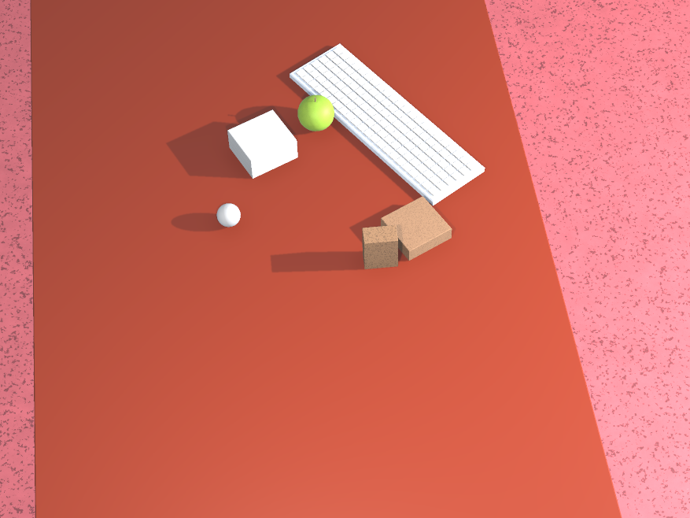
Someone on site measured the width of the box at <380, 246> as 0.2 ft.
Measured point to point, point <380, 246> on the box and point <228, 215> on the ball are 1 ft apart.
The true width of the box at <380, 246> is 0.2 ft.
